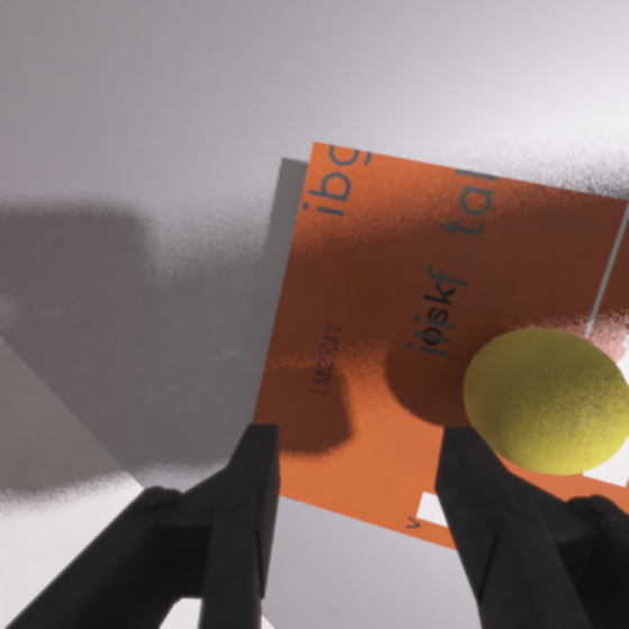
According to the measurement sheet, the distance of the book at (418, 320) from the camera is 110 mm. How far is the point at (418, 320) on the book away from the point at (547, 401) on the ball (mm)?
Around 43 mm.
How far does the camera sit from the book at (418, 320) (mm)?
110 mm.
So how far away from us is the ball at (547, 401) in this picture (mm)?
Around 74 mm.
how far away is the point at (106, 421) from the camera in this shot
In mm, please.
Around 148 mm.
